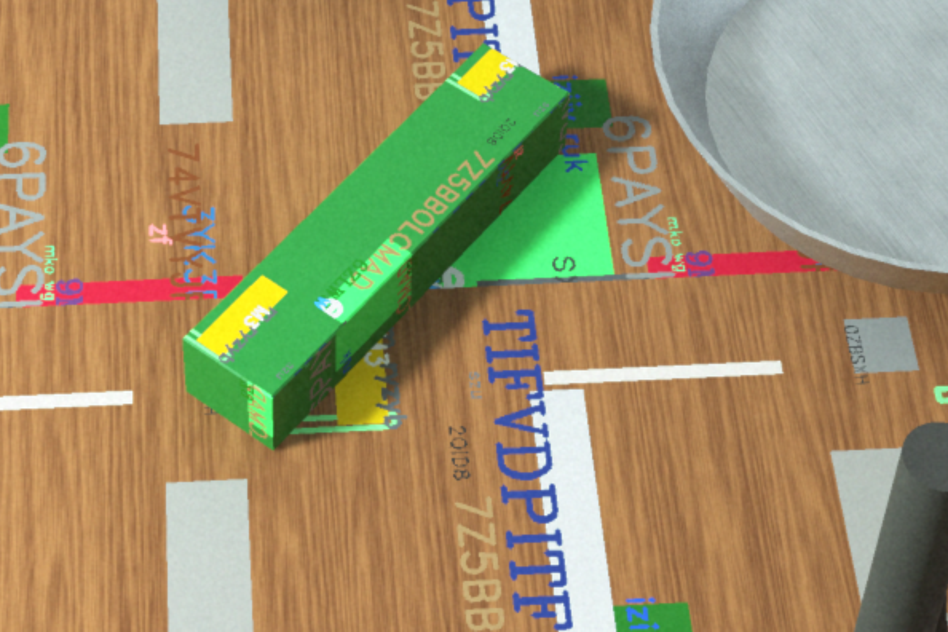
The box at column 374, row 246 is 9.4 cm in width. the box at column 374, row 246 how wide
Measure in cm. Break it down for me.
Physical size ≈ 9.4 cm (as stated)
No estimate is needed, so the answer is 9.4 cm.
